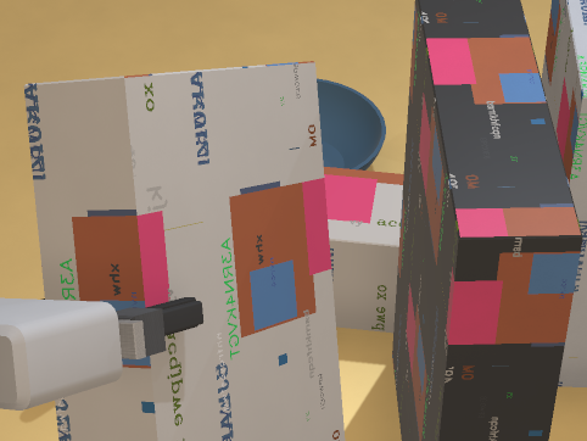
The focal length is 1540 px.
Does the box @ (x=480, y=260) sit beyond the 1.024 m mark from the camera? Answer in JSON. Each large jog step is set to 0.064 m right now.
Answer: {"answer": false}
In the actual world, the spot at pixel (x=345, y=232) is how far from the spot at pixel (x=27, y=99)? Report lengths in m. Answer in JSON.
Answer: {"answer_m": 0.322}
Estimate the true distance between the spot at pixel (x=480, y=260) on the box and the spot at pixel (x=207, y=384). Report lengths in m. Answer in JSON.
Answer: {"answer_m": 0.138}
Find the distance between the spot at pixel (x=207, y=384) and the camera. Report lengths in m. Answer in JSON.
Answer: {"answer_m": 0.7}
